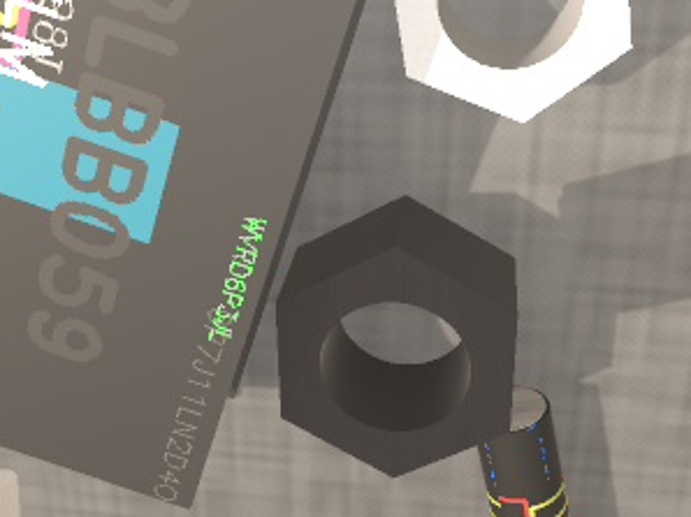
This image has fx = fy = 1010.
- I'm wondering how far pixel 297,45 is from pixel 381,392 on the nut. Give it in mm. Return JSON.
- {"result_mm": 73}
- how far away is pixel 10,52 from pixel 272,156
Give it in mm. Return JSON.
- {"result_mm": 38}
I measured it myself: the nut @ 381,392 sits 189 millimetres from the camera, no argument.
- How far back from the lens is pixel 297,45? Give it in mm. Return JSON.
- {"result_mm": 137}
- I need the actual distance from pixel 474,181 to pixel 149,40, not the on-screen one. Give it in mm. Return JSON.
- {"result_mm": 66}
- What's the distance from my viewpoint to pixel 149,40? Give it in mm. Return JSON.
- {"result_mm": 139}
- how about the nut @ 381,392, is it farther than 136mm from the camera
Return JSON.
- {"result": true}
